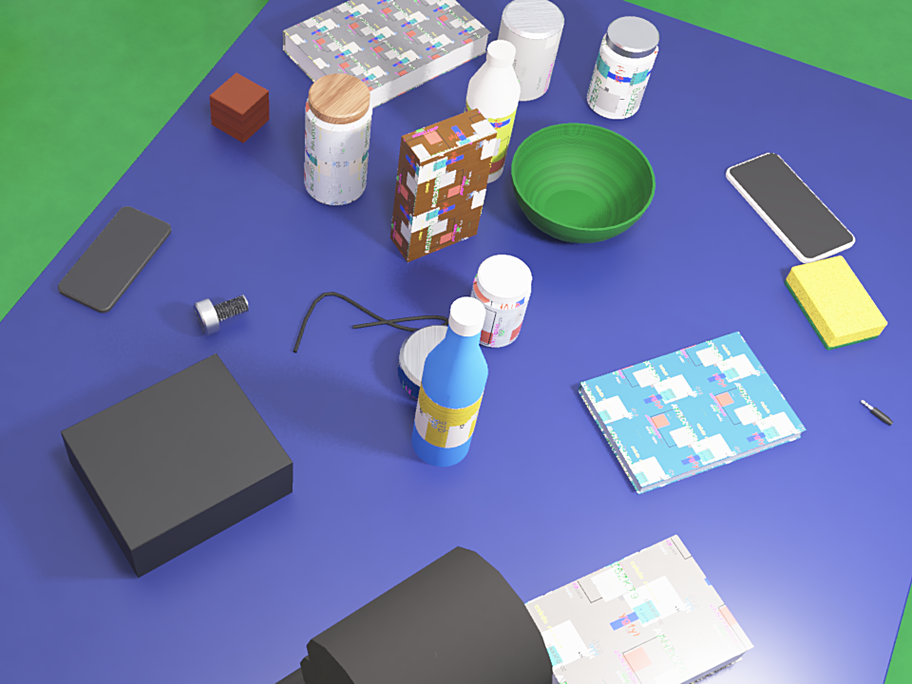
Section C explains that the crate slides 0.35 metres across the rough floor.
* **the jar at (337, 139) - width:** 0.07 metres
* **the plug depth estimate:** 1.27 metres
